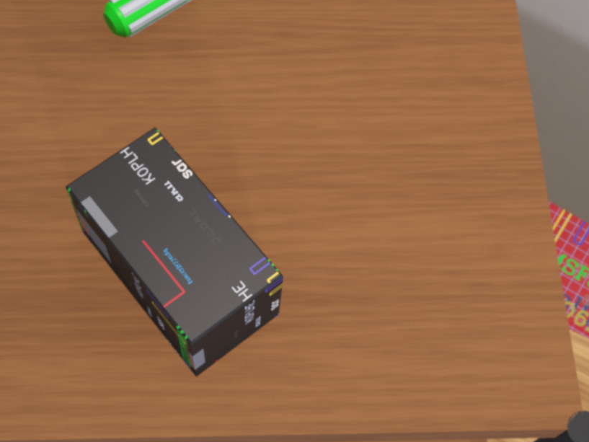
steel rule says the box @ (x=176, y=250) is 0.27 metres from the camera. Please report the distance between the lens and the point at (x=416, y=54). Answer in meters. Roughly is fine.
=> 0.34 metres
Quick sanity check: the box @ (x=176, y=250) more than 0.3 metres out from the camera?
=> no
